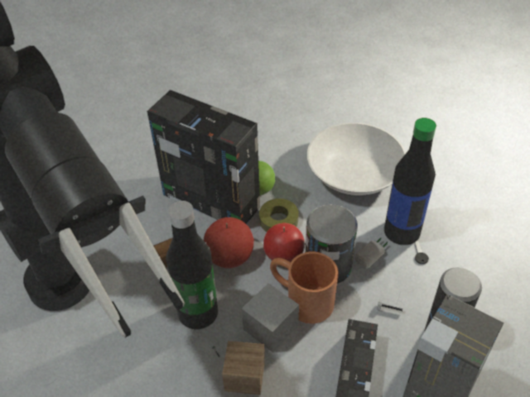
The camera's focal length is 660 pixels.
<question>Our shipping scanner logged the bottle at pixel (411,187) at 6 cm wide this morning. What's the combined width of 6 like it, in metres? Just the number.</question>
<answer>0.36</answer>
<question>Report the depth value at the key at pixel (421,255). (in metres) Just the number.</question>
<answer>1.084</answer>
